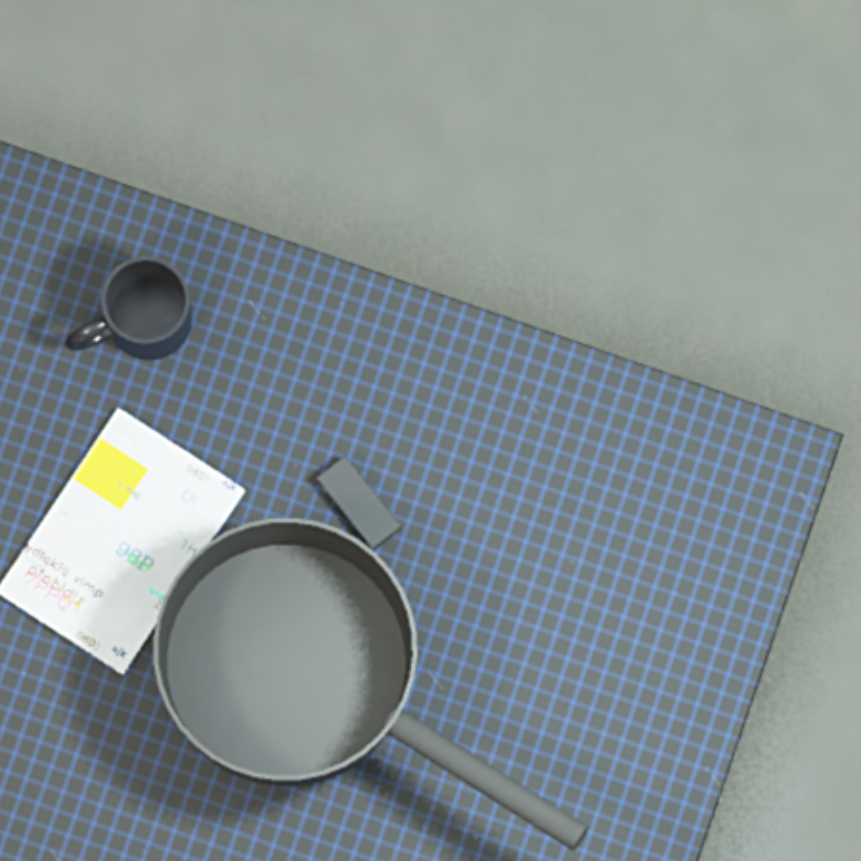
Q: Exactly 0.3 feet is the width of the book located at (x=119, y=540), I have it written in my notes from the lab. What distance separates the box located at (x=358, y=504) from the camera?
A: 8.2 feet
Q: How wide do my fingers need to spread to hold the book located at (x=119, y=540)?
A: 0.3 feet
